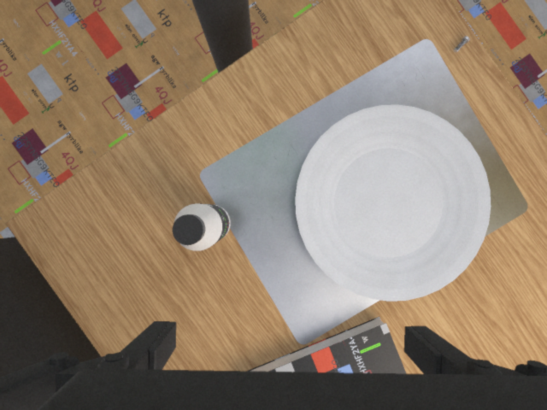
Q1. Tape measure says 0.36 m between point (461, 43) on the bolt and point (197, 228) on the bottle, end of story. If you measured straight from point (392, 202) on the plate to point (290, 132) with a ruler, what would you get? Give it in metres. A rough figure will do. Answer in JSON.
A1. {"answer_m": 0.14}

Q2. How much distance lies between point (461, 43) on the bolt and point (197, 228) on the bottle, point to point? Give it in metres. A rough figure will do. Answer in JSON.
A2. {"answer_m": 0.36}

